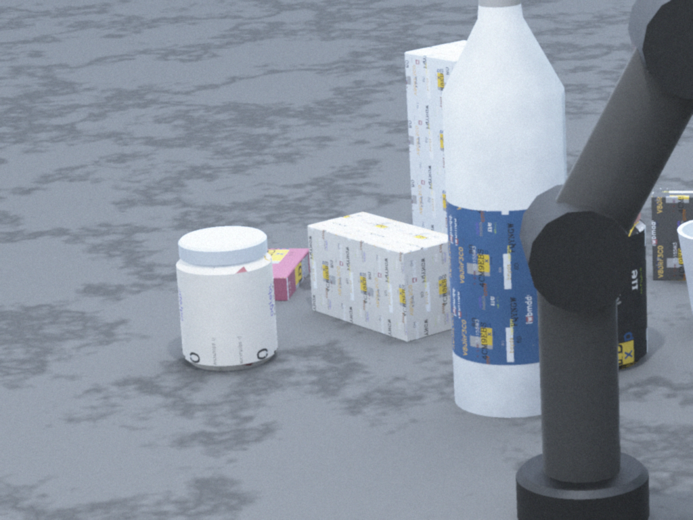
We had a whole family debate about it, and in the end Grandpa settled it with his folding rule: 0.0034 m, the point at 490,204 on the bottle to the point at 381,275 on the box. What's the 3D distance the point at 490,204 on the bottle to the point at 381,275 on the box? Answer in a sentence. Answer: 0.0034 m can't be right. It looks like about 0.25 m.
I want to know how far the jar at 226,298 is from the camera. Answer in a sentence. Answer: The depth is 1.75 m.
